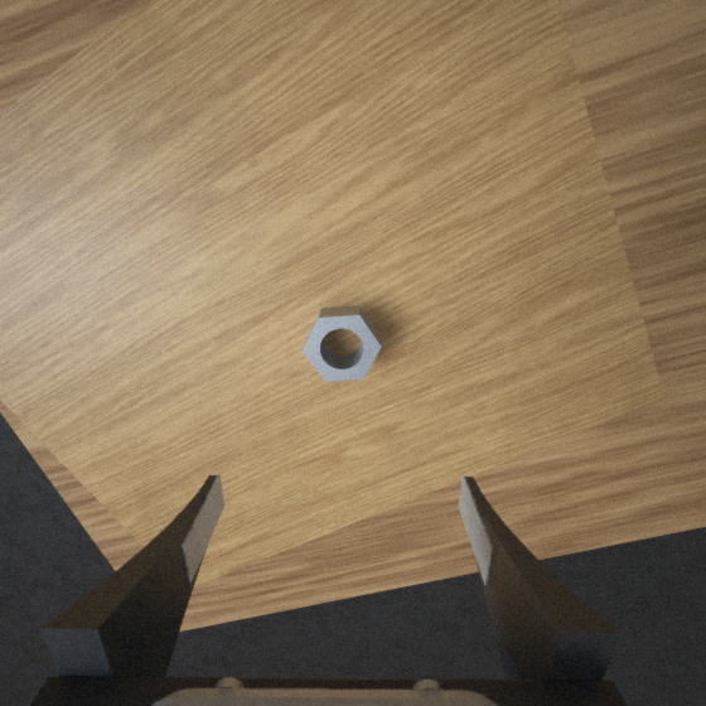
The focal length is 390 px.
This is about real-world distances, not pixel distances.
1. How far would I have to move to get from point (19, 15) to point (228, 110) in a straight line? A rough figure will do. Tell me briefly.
Somewhere around 10 cm.
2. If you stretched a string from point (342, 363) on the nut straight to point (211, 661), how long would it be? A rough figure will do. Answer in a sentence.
It comes to 222 cm.
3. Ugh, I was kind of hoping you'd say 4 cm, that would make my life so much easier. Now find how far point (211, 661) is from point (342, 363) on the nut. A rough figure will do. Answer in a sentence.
I'd say 222 cm.
